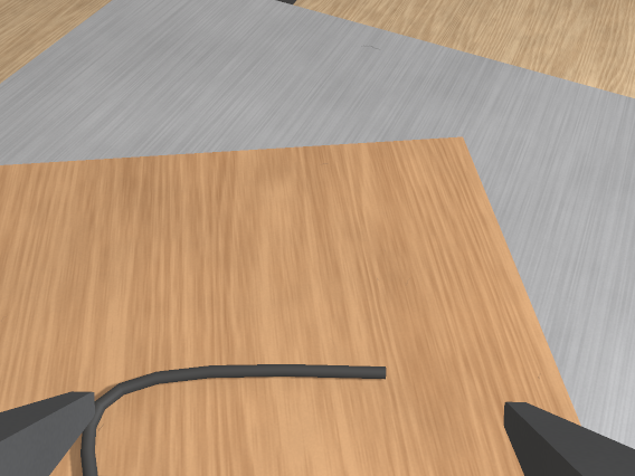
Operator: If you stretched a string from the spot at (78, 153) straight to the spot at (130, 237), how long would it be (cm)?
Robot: 6.1 centimetres
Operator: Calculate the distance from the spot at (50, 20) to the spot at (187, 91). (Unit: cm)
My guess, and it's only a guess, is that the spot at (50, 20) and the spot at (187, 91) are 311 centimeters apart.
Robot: 147.4 centimetres
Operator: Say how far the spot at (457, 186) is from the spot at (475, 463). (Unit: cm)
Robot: 13.1 centimetres
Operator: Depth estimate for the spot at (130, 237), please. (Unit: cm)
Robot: 27.5 centimetres
